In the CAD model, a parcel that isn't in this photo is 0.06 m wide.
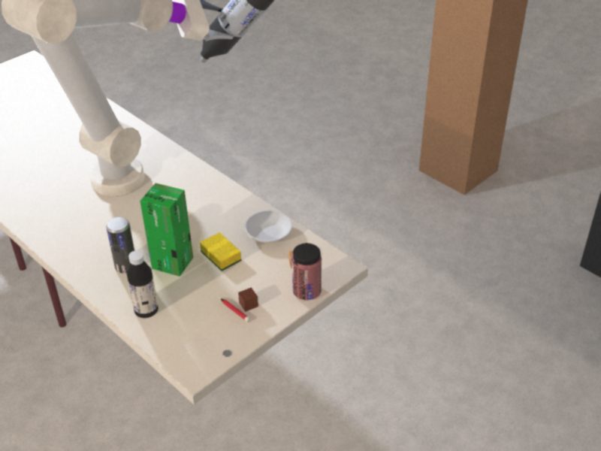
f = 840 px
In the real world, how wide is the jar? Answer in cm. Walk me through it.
Depth: about 182.6 cm
Opposite edges: (292, 271), (321, 271)
Size in the image = 321 - 292 = 29 px
Physical size = depth * size in the image / focal length = 182.6 * 29 / 840 = 6.3 cm
